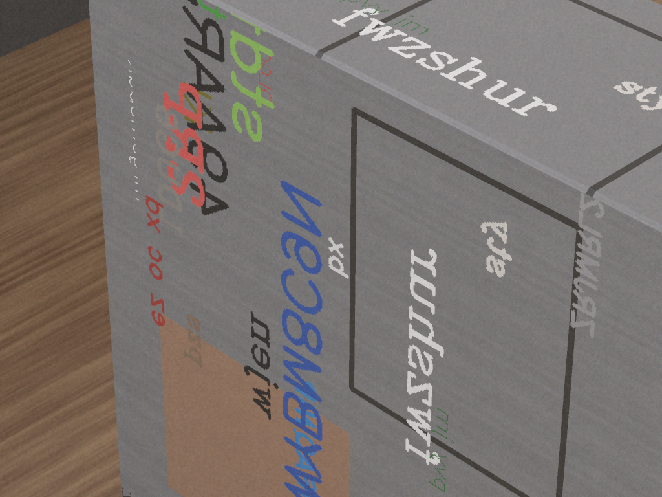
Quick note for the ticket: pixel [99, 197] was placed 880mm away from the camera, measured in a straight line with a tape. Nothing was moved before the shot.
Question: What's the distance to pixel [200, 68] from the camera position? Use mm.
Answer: About 401mm.

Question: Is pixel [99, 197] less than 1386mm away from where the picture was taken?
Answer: Yes.

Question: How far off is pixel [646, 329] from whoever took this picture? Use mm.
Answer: About 344mm.

